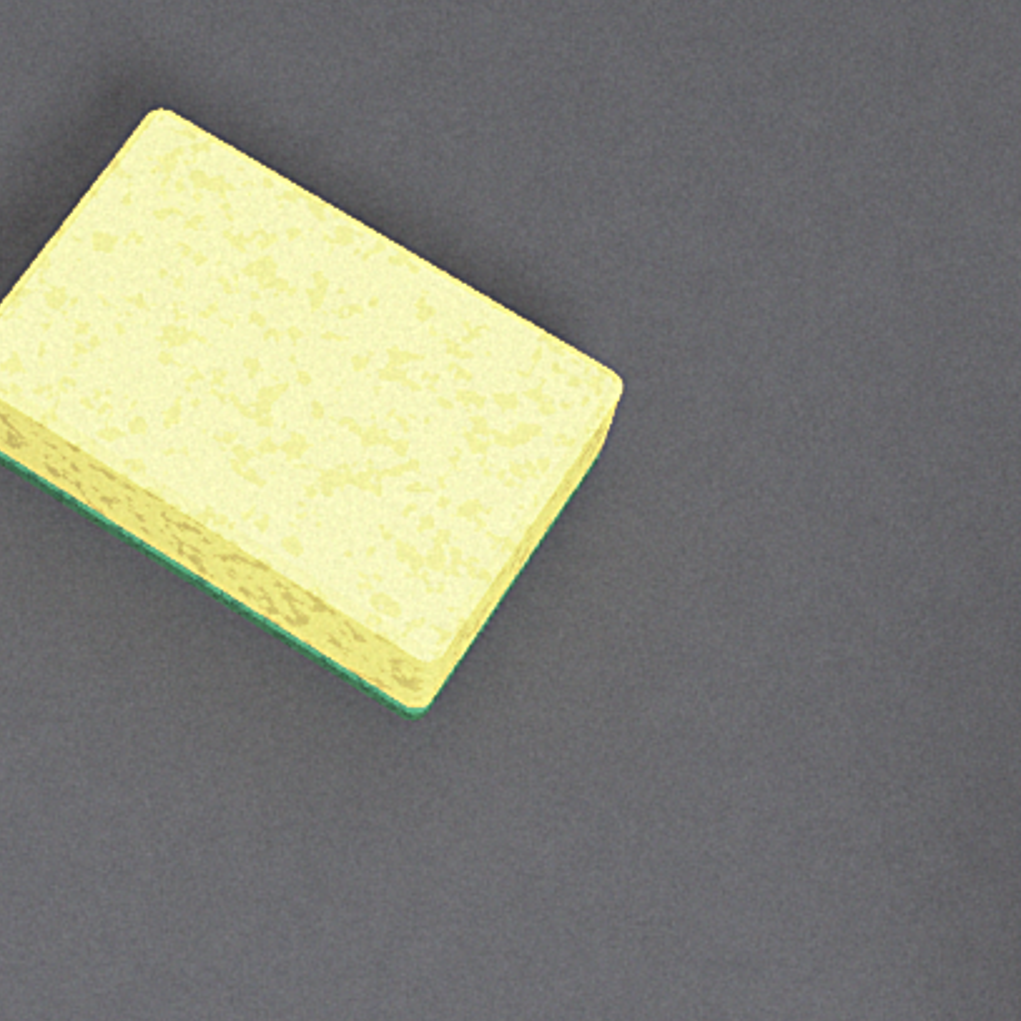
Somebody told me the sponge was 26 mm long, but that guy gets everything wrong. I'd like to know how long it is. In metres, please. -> 0.103
